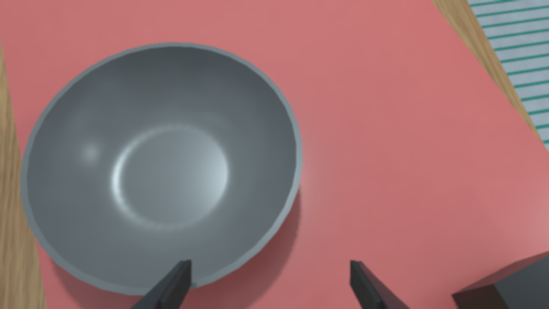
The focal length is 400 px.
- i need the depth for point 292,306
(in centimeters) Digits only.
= 19.7
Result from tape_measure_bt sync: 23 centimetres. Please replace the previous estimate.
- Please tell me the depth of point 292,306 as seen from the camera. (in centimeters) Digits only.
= 23
